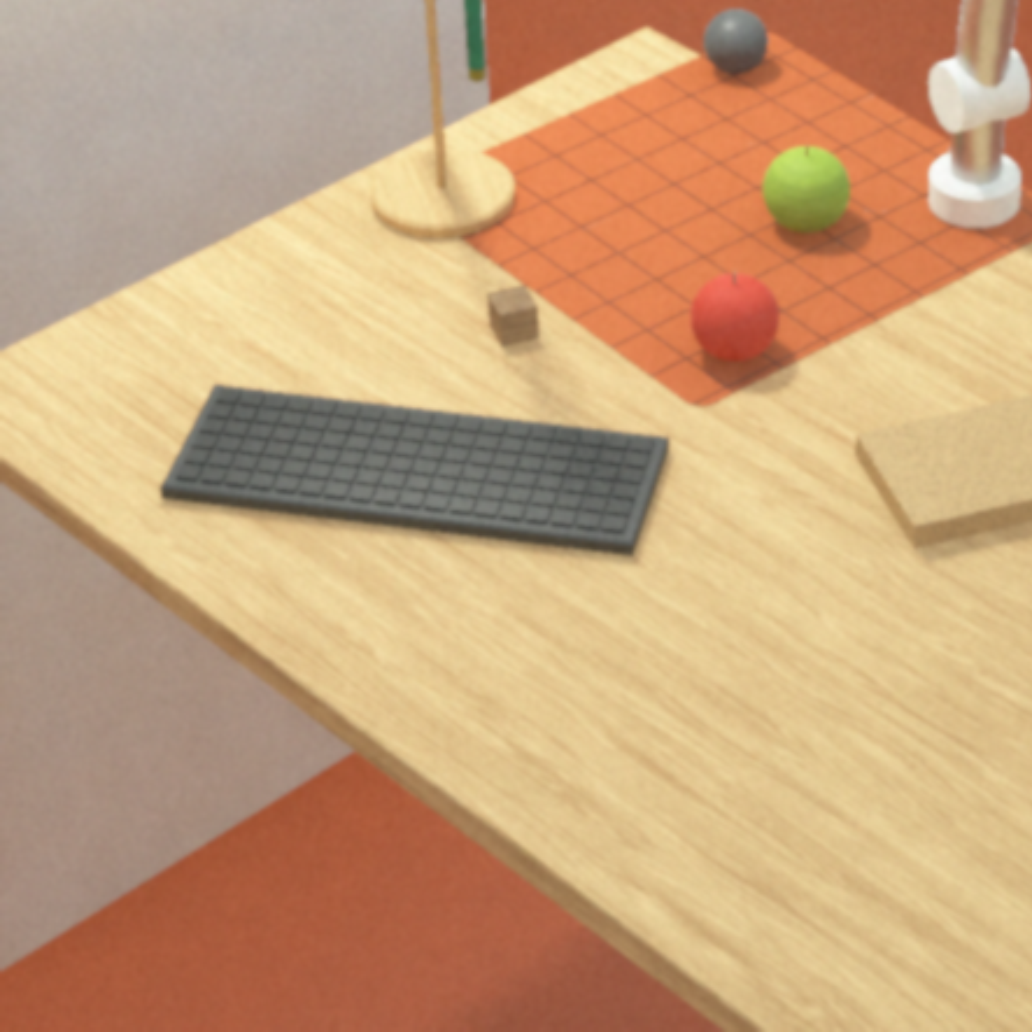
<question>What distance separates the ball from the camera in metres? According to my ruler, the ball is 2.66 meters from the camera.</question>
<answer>2.66 meters.</answer>
